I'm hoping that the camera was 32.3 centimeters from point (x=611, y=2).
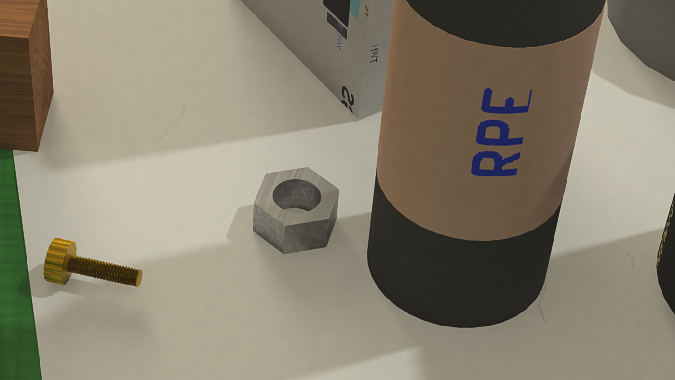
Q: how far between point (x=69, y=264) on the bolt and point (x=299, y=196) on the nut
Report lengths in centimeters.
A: It's about 8.3 centimeters.
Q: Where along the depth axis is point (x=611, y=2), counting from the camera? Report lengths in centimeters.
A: Maybe 65.5 centimeters.
